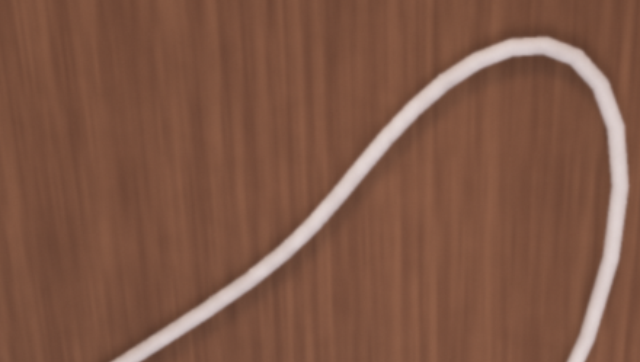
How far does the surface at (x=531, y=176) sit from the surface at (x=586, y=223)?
approx. 1 inch
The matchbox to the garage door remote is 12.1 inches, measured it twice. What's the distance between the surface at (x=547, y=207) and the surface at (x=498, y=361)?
approx. 2.2 inches
